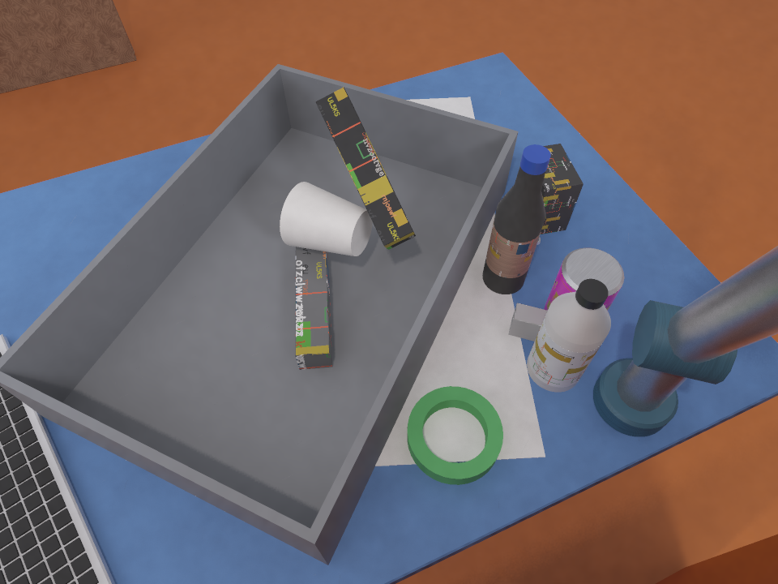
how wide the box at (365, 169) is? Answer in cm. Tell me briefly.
Measured across, the box at (365, 169) comes to 3.9cm.
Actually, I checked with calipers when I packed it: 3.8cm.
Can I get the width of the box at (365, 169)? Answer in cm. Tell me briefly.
In reality, the box at (365, 169) is 3.8cm wide.
